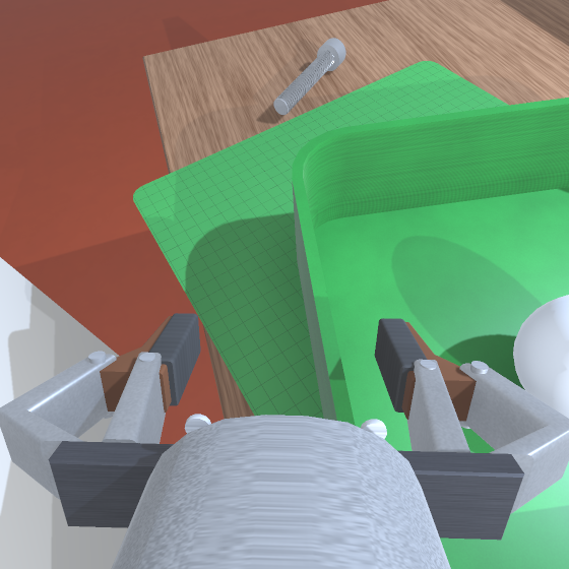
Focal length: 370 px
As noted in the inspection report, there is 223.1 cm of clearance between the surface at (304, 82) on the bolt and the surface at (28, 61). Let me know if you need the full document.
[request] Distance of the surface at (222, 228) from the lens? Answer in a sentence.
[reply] The surface at (222, 228) is at a depth of 27.9 cm.
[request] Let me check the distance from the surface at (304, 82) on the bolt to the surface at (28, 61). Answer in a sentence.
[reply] Taking depth into account, the surface at (304, 82) on the bolt and the surface at (28, 61) are 223.1 cm apart.
